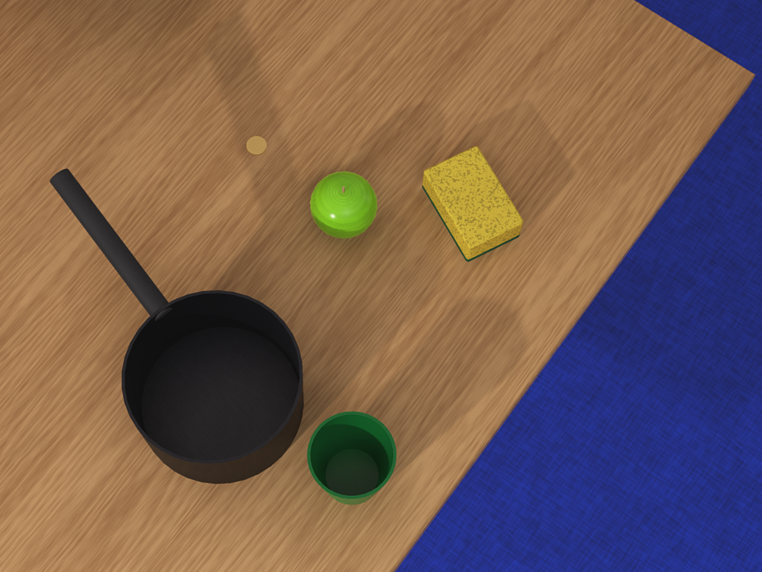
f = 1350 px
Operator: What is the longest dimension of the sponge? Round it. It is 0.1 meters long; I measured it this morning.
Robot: 0.1 meters.
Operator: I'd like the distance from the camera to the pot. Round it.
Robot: 1.3 meters.
